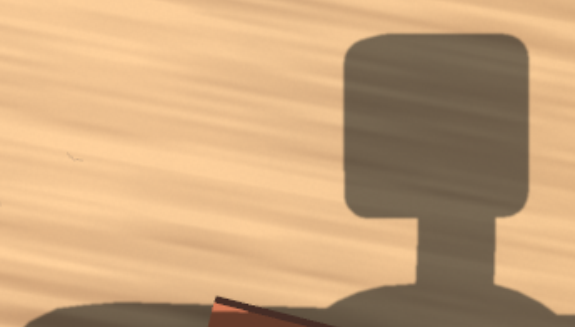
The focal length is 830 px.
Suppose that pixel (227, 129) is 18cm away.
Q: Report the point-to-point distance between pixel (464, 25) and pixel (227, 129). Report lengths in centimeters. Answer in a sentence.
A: It comes to 5.6cm.
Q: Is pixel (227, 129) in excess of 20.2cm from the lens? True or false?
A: false
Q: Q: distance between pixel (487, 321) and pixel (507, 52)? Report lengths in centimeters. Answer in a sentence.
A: I get 5.9cm.
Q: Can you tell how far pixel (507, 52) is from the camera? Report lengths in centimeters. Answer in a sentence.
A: It's 18.1cm away.
